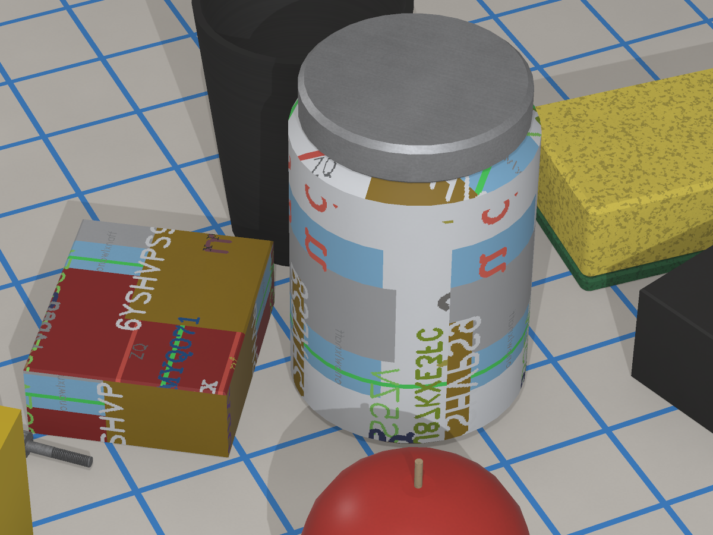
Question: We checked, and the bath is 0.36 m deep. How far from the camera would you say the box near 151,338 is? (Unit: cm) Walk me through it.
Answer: Real size ~ 7.9 cm
Endpoints: (41, 323), (260, 350)
Apparent size = sqrt((260 - 41)**2 + (350 - 323)**2) = 221 px
Focal length ~ 2720 px
Distance from the camera = focal length * real size / apparent size = 2720 * 7.9 / 221 = 97.2 cm
